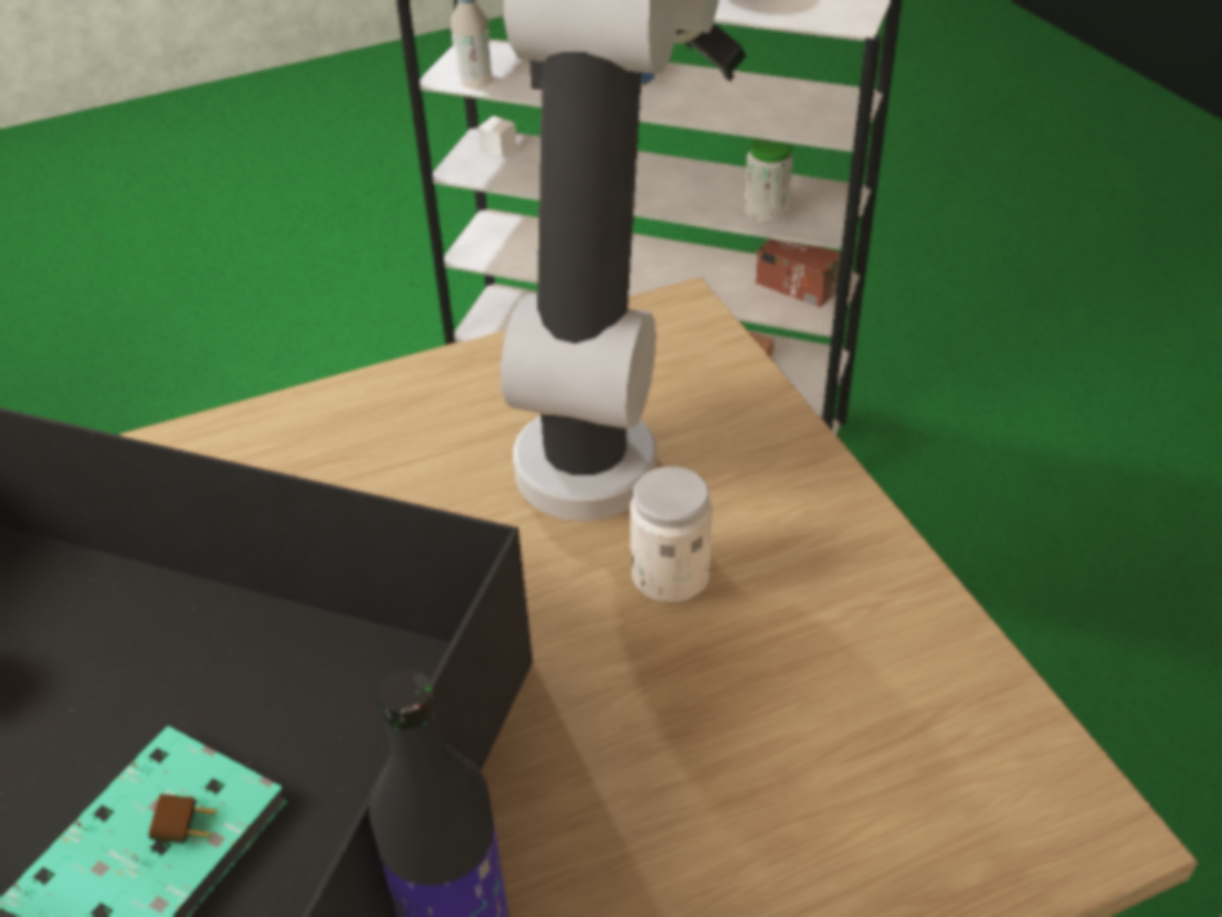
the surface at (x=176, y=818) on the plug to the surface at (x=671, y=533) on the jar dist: 455 millimetres
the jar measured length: 123 millimetres
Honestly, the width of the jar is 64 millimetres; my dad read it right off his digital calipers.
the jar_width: 64 millimetres
